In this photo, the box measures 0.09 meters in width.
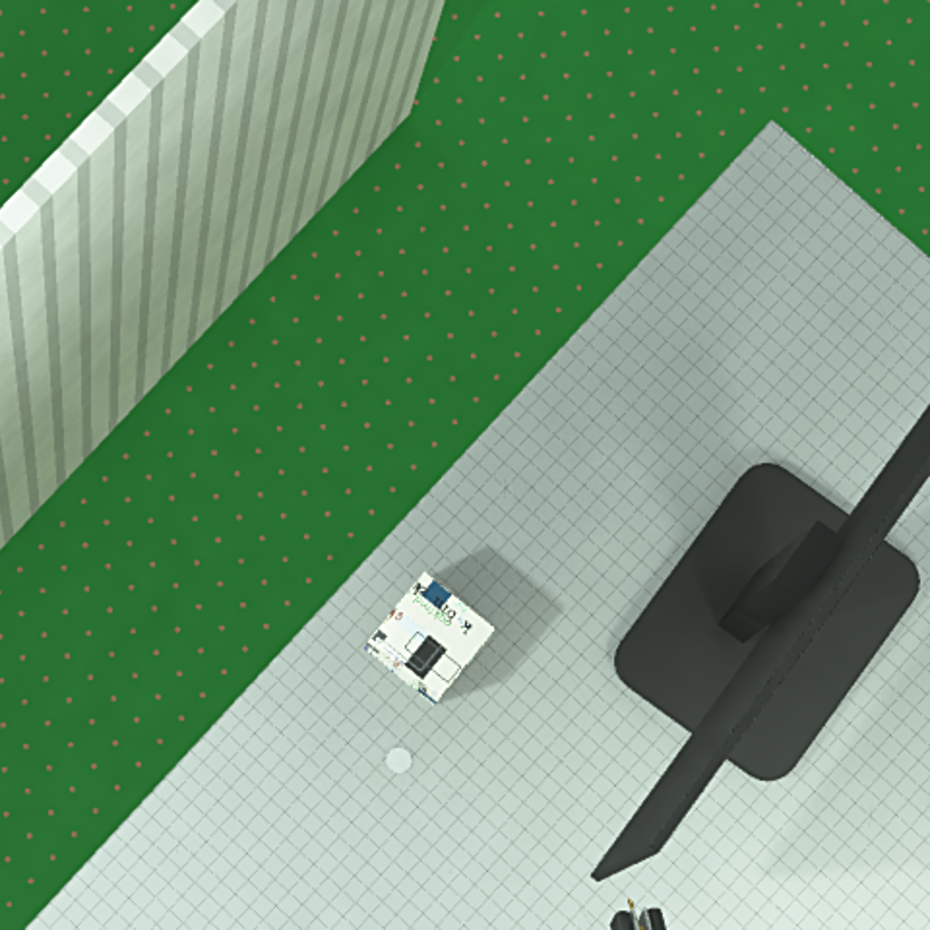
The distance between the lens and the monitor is 3.82 meters.
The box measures 0.09 meters across.
